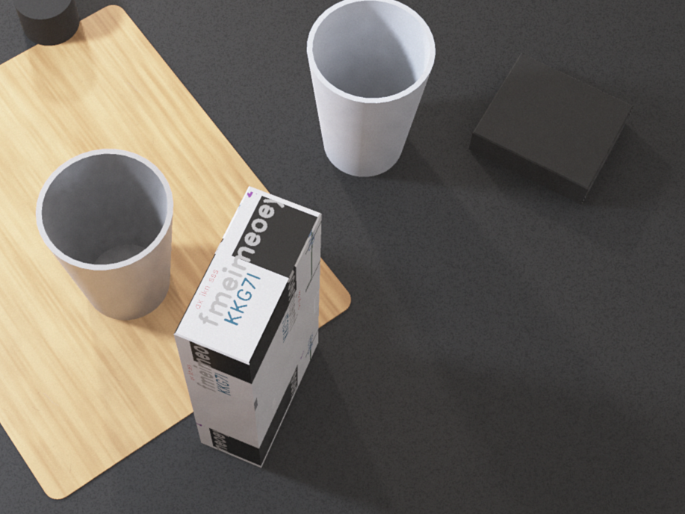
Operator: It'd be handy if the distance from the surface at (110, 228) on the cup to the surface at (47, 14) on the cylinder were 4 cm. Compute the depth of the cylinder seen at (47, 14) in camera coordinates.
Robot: Approx. 80.8 cm.
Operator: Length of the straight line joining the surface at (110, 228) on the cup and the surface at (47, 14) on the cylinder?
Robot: Approx. 16 cm.
